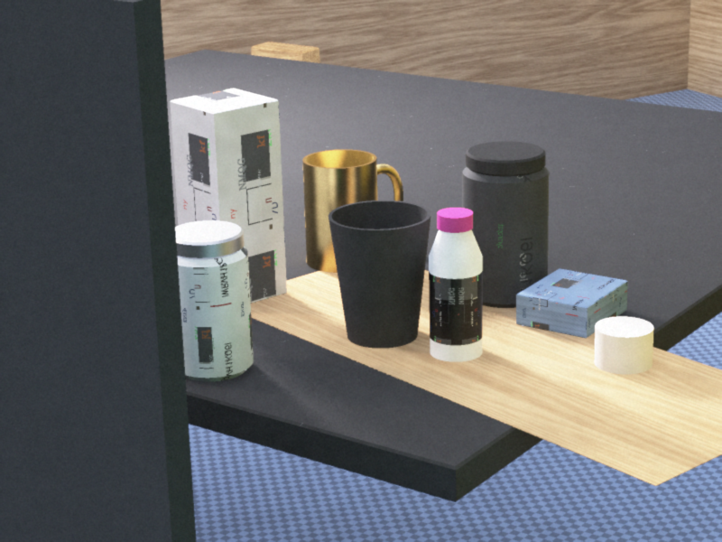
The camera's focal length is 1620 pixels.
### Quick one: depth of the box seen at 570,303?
142.4 cm

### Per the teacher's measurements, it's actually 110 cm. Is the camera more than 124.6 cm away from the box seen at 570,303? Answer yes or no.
no

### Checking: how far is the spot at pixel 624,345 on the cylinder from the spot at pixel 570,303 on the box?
7.7 cm

